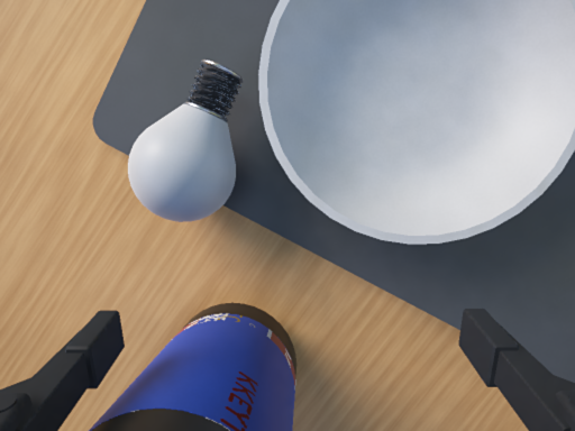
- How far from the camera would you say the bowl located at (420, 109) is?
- About 151 mm
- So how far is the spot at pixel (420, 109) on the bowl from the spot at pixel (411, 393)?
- About 120 mm
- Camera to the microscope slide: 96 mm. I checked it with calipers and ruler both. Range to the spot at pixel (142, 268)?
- About 169 mm
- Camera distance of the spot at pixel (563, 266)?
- About 156 mm
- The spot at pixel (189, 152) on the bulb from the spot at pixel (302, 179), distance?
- About 40 mm
